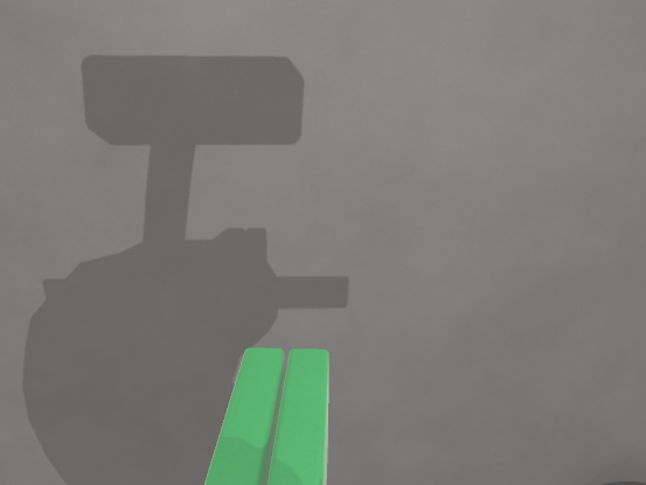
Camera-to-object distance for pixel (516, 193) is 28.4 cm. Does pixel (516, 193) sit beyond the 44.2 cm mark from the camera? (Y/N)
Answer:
N
